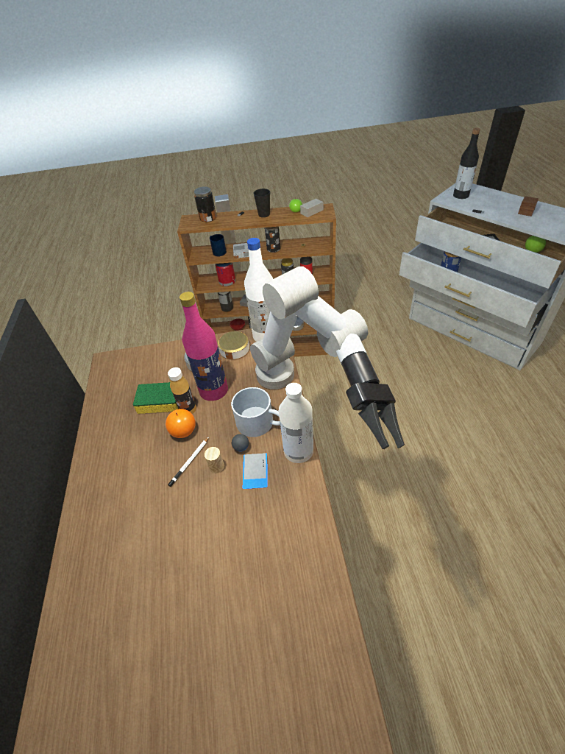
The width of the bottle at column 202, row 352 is 3 inches.
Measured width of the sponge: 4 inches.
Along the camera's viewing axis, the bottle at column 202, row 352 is 40 inches out.
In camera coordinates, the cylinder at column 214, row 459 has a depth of 38 inches.
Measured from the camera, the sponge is 44 inches away.
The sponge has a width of 4 inches.
